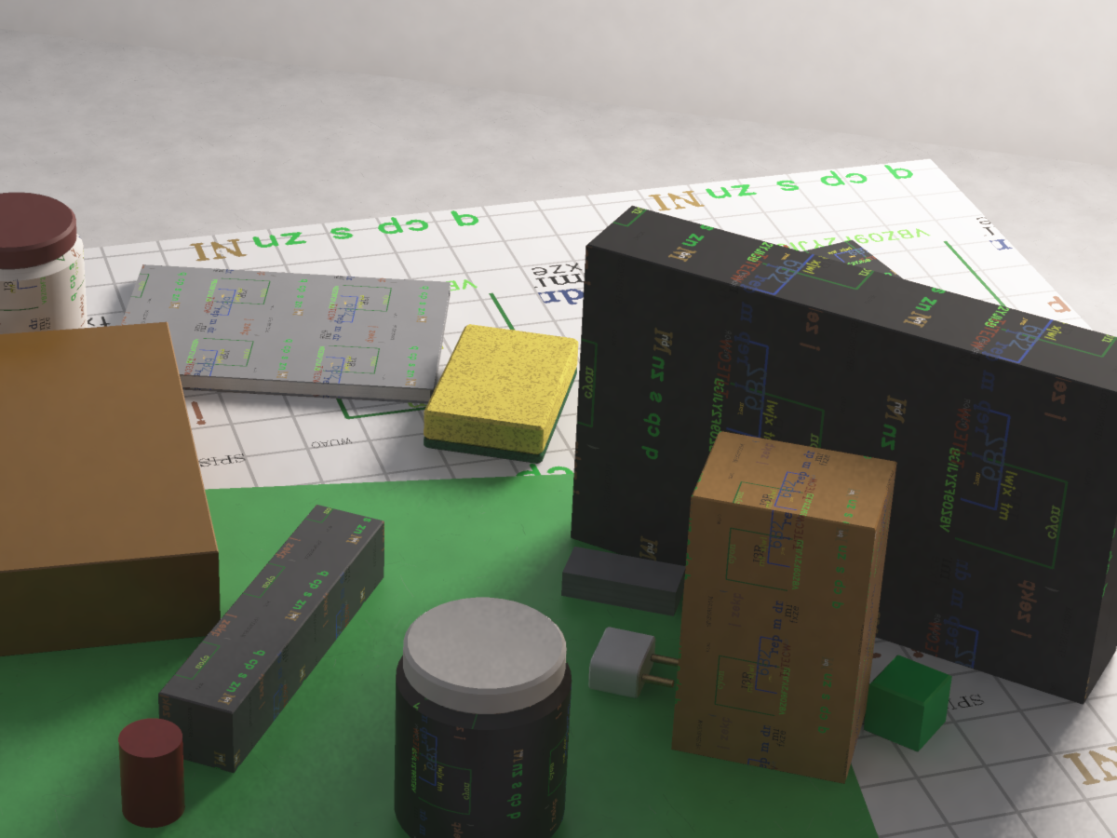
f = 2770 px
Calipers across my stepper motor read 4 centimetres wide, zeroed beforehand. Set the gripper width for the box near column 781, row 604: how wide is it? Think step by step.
Depth: about 138.3 cm
Endpoints: (683, 595), (877, 619)
Apparent span = sqrt((877 - 683)^2 + (619 - 595)^2) = 195 px
Actual span = depth * apparent span / focal length = 138.3 * 195 / 2770 = 9.7 cm
